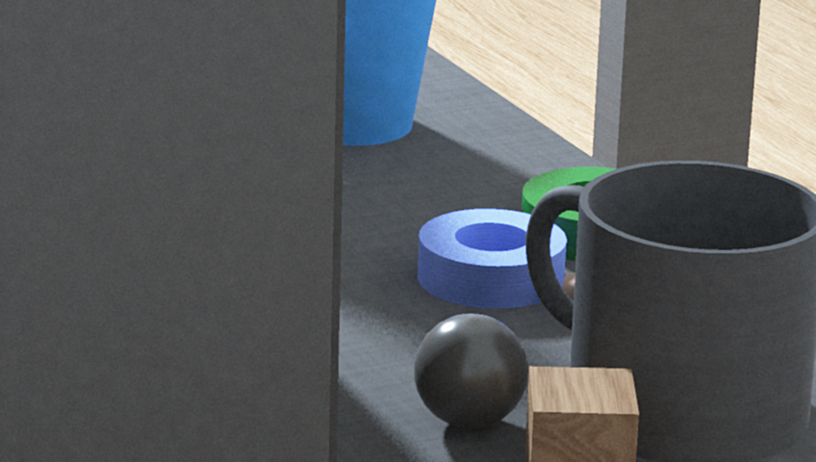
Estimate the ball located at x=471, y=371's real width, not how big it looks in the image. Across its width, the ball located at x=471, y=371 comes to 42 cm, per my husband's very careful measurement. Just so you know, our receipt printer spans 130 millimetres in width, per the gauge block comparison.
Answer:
That 42 cm doesn't fit this picture. I'd estimate 42 millimetres.
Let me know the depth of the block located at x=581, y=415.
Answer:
983 millimetres.
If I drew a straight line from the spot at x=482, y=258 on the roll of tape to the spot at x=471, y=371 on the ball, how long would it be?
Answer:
134 millimetres.
